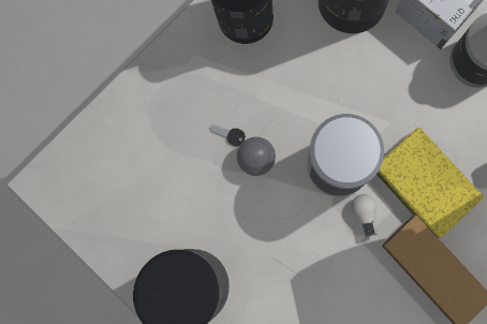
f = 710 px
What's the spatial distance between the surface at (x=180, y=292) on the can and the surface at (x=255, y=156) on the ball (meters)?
~0.156 m
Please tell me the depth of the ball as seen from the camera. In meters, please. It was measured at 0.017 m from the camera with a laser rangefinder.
0.017 m can't be right. It looks like about 0.705 m.
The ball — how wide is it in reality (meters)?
My estimate is 0.037 m.
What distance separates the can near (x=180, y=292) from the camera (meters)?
0.608 m, roughly.
